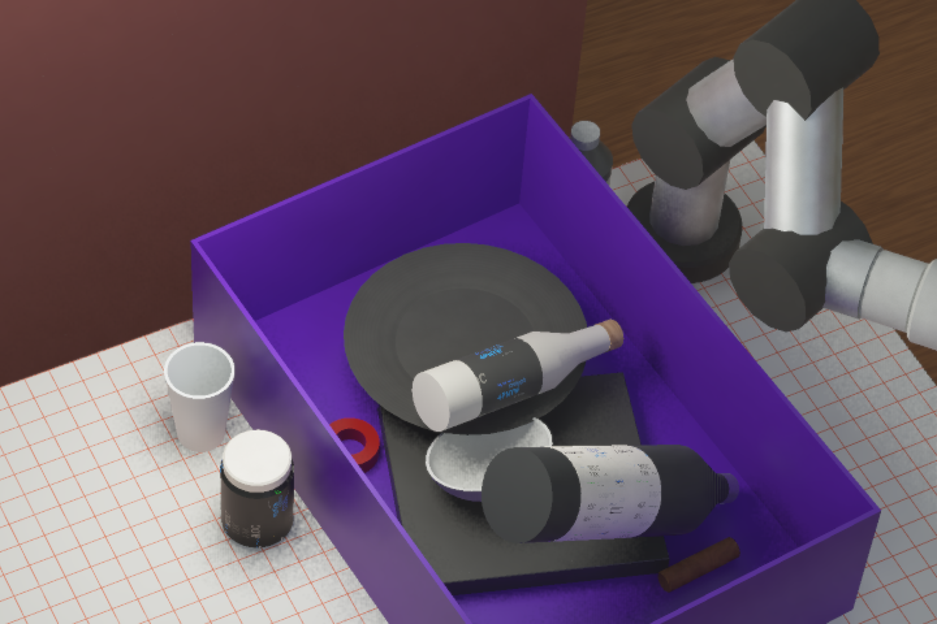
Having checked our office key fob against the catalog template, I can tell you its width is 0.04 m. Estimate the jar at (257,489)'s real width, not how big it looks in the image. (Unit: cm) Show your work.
Distance ≈ 285.6 cm
Edge pixels: (220, 488), (293, 488)
Span in the image = 293 - 220 = 73 px
Focal length ≈ 2980 px
Physical span = distance · span in the image / focal length = 285.6 · 73 / 2980 = 7.0 cm
